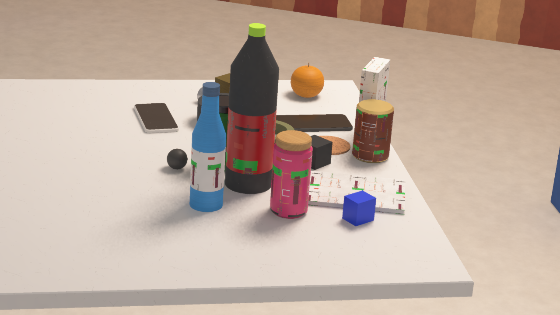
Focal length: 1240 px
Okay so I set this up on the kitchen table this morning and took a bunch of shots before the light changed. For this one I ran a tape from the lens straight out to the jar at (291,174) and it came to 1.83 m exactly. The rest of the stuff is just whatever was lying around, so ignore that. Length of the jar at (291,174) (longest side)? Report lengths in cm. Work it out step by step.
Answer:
Depth ≈ 183.0 cm (from the question)
Edge pixels: (287, 218), (294, 130)
Apparent size = √((294 − 287)² + (218 − 130)²) = 88 px
Actual size = depth × apparent size / focal length = 183.0 × 88 / 1240 = 13.0 cm
